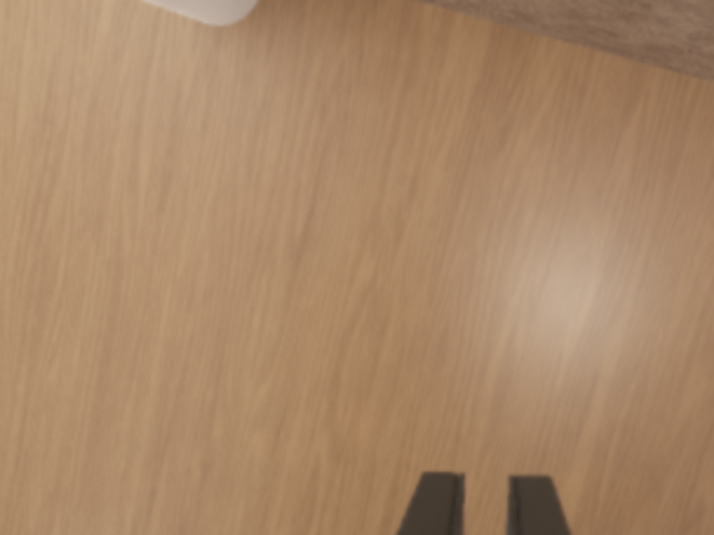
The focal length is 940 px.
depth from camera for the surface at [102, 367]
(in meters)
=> 1.059 m.
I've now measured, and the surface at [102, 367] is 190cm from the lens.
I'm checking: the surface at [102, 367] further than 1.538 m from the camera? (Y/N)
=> Y.
